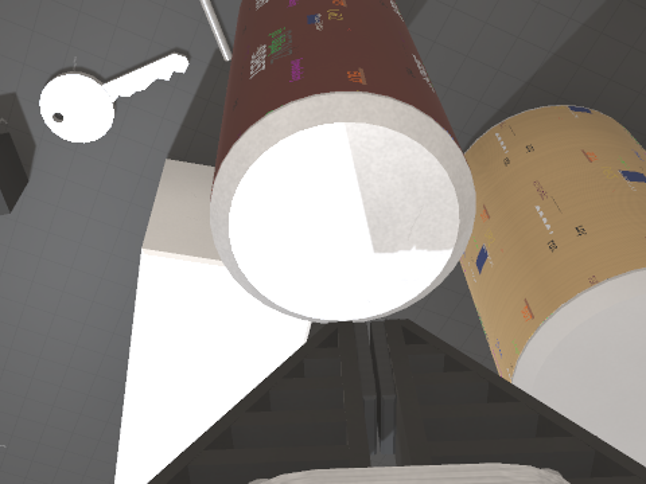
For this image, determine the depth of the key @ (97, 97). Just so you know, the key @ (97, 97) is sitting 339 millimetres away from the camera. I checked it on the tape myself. 339 millimetres
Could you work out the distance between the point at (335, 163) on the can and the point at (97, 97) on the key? 190 millimetres
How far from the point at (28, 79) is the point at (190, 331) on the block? 129 millimetres
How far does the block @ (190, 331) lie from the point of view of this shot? 313 millimetres
